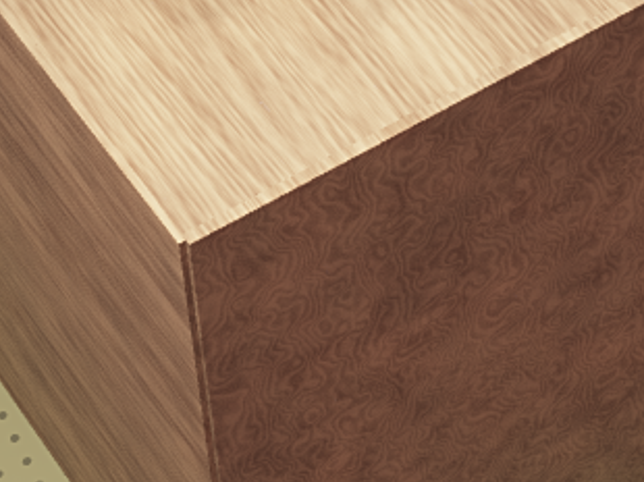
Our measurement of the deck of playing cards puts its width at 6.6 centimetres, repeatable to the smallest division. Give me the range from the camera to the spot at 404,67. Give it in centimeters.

around 114.5 centimetres

